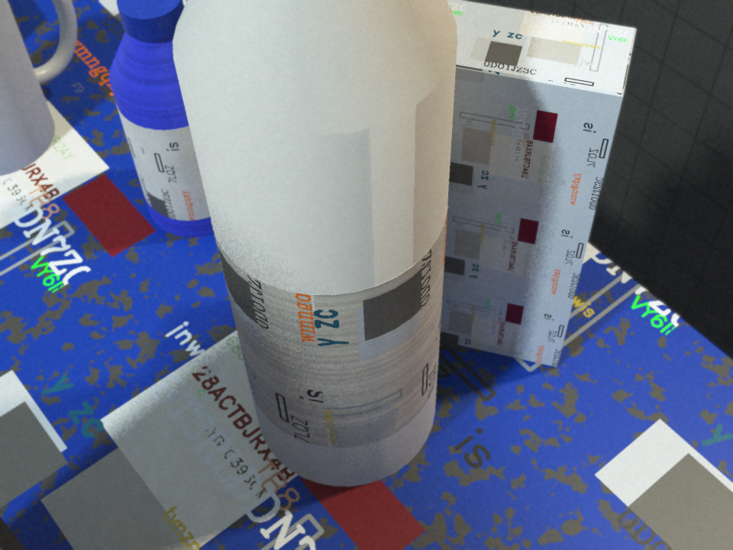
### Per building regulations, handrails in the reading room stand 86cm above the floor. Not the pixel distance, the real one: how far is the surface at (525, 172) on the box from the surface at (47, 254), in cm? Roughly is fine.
29cm

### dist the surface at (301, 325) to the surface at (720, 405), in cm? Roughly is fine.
24cm

